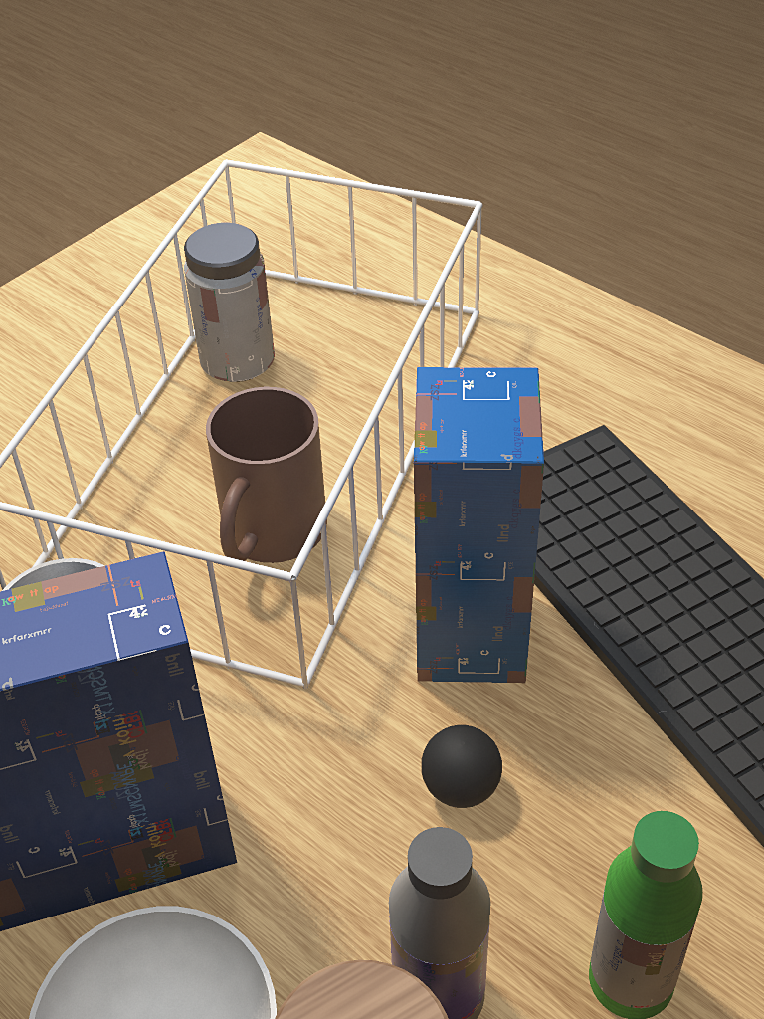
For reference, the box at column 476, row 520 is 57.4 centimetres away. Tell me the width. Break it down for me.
Depth = 57.4 cm (your figure)
Endpoints: (415, 524), (538, 524)
Apparent size = 538 - 415 = 123 px
Focal length ≈ 1330 px
Physical size = depth * apparent size / focal length = 57.4 * 123 / 1330 = 5.3 cm
